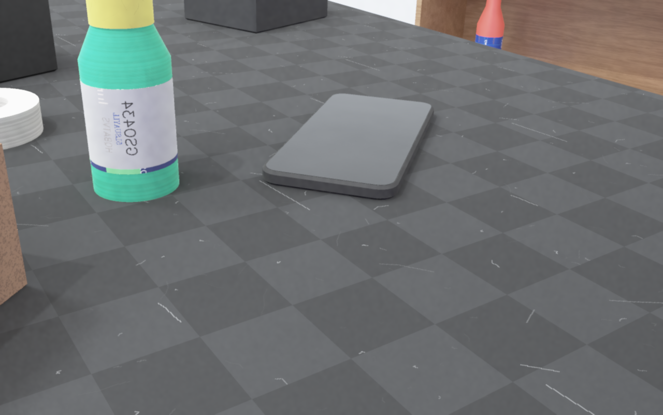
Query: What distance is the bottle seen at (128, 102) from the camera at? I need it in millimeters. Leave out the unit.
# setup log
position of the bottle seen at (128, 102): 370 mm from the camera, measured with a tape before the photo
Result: 370
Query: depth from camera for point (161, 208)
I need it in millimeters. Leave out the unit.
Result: 389
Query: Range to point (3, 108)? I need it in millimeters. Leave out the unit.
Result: 466
